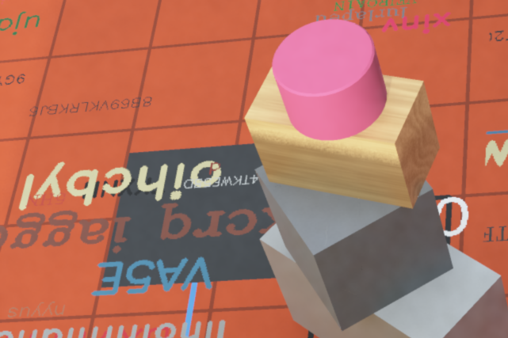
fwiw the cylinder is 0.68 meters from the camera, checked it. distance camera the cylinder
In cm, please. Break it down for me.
Depth = 68.0 cm (from the question)
So the depth is 68.0 cm.
